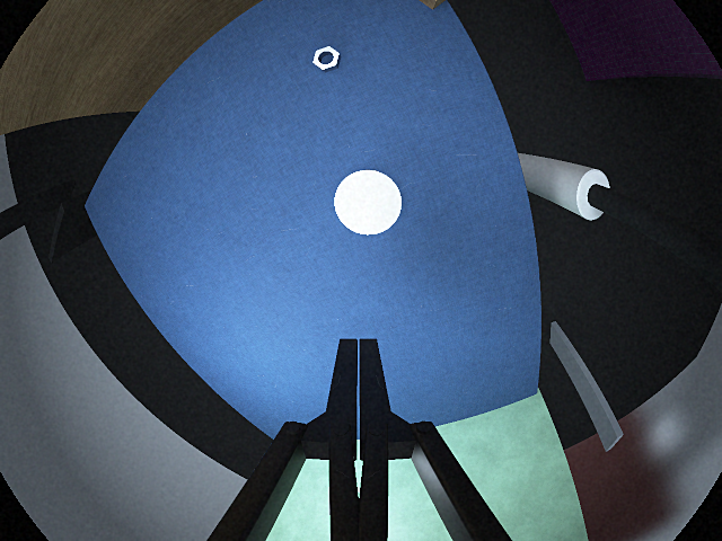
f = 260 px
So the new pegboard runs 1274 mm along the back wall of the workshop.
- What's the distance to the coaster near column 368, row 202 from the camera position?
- 359 mm.
